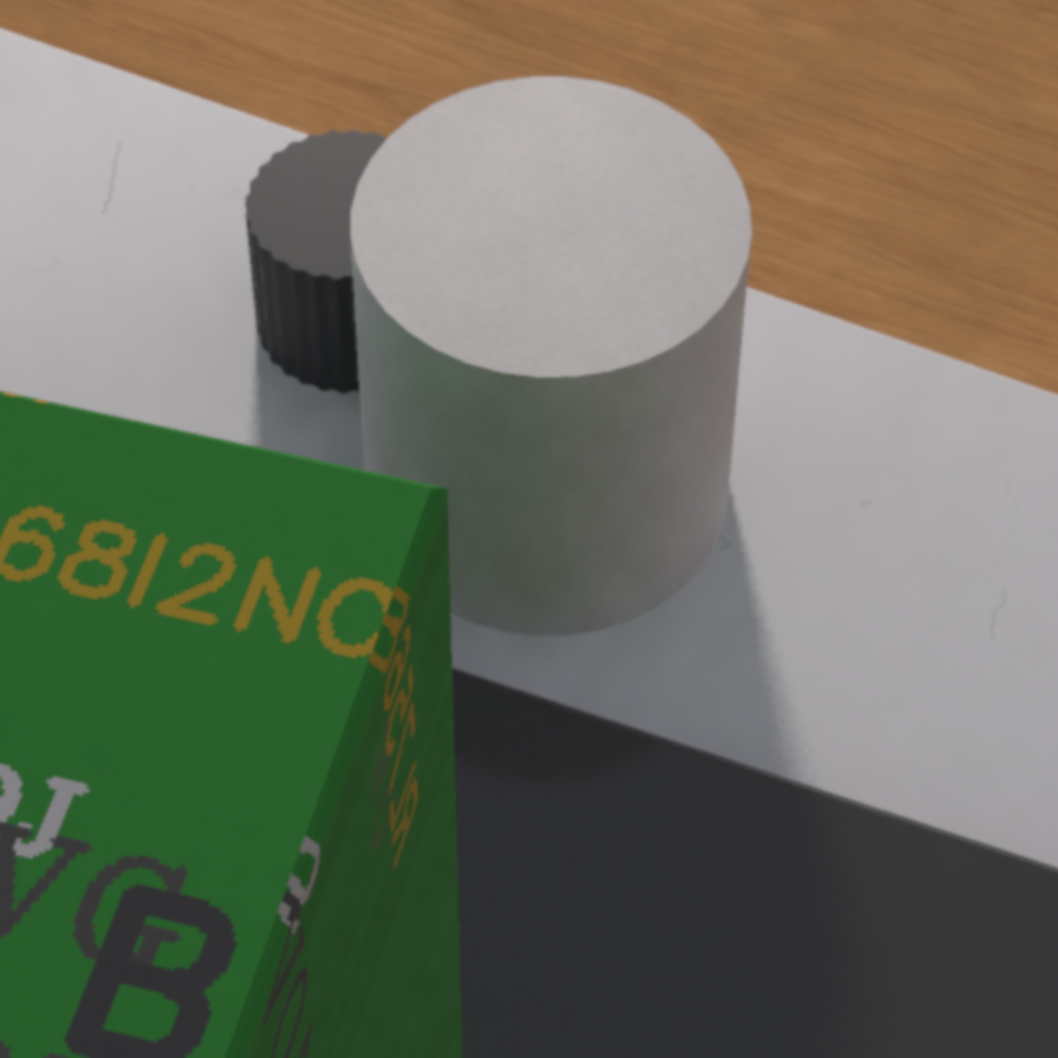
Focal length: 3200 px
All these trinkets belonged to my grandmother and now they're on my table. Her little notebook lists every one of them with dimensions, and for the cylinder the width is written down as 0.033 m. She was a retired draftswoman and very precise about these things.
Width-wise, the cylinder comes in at 0.033 m.
